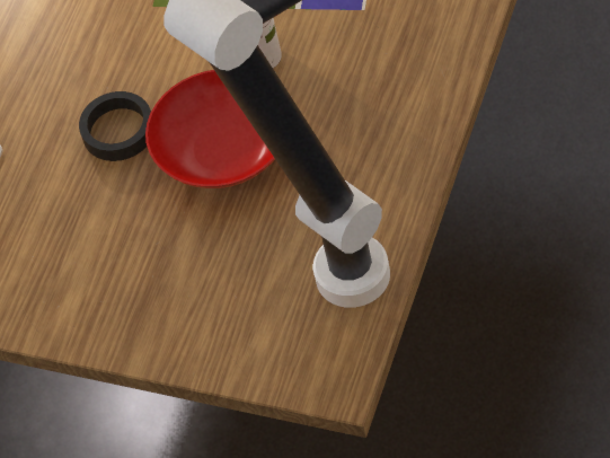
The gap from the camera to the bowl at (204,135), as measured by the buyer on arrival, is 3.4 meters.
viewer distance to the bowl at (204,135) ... 3.4 meters
